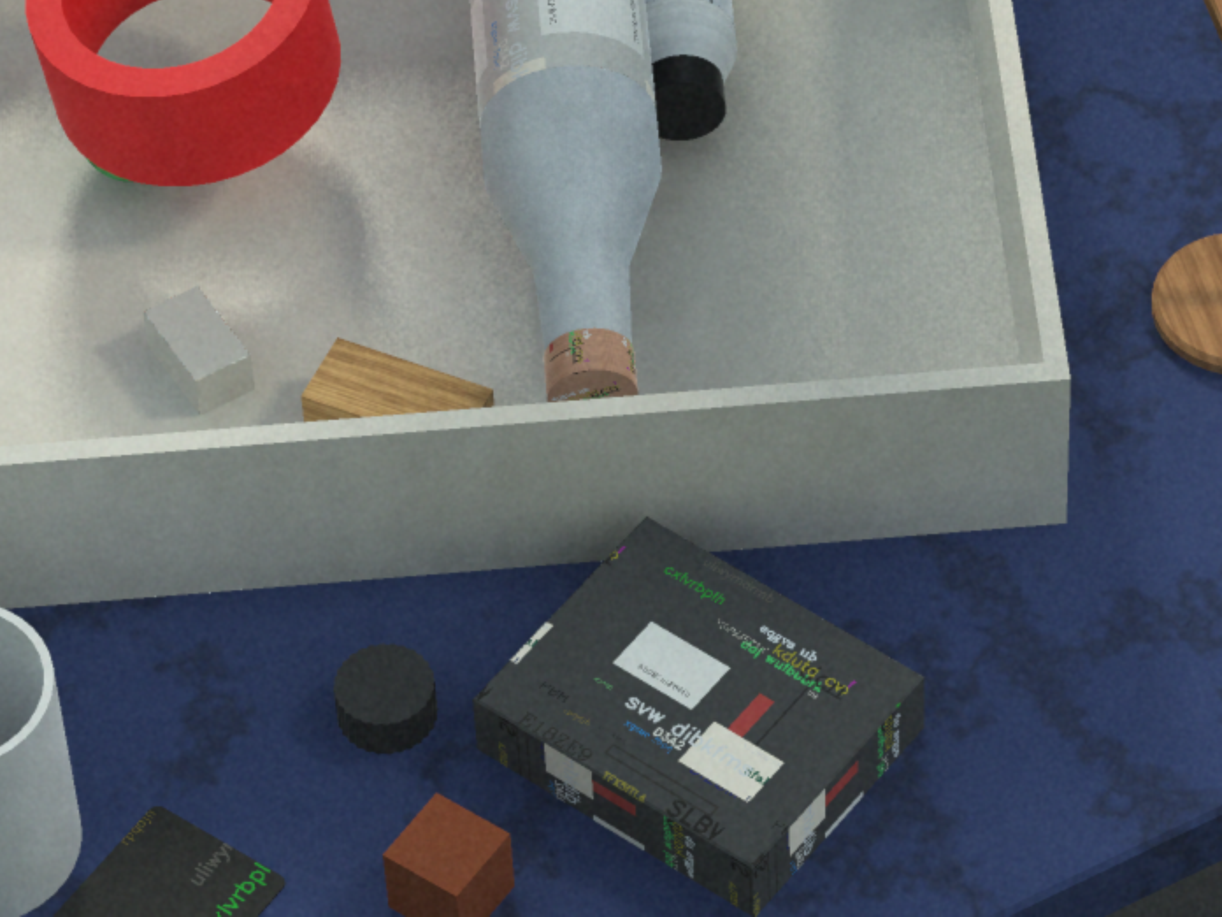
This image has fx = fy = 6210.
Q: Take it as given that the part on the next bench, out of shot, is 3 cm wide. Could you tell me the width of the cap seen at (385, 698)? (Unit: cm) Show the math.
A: Distance: about 199.7 cm
Opposite edges: (337, 703), (434, 693)
Size in the image = sqrt((434 - 337)^2 + (703 - 693)^2) = 98 px
True size = distance * size in the image / focal length = 199.7 * 98 / 6210 = 3.2 cm
